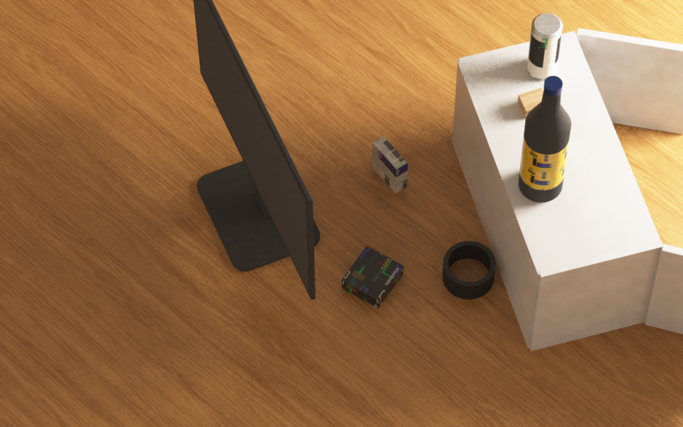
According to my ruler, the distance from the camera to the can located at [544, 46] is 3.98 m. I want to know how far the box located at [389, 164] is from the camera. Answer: about 4.2 m
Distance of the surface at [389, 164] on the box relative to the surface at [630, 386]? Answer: about 0.59 m
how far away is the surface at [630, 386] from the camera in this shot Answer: about 4.05 m
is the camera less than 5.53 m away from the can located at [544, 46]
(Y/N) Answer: Y
